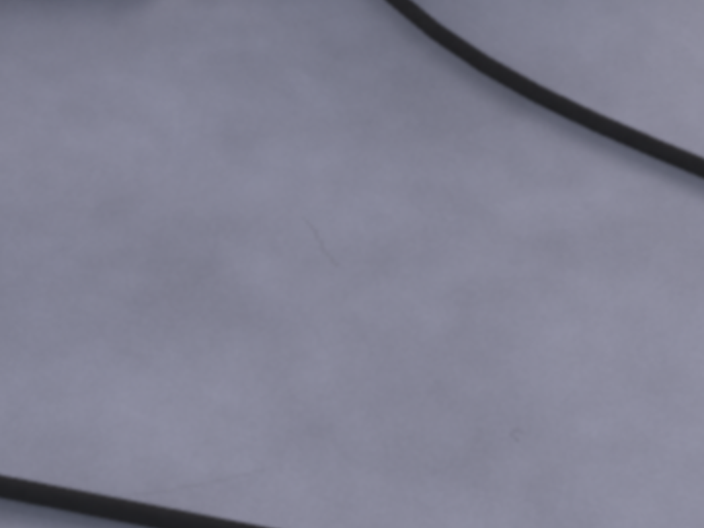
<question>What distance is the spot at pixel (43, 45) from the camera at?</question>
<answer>500 mm.</answer>
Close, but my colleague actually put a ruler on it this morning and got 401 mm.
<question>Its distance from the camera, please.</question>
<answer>401 mm.</answer>
